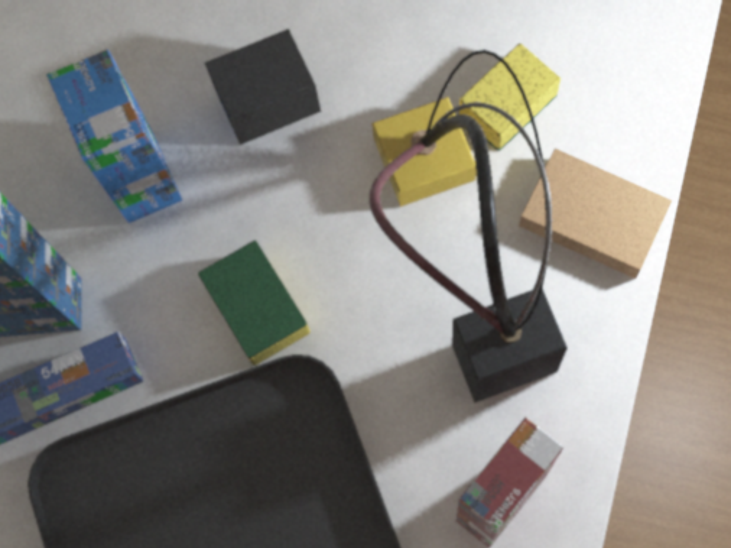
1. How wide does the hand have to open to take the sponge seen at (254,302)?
65 millimeters
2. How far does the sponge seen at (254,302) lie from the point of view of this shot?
1152 millimeters
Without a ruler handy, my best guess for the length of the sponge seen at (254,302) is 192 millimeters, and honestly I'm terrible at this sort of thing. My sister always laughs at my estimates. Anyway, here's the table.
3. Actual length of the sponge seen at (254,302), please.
108 millimeters
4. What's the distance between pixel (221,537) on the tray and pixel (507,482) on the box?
317 millimeters
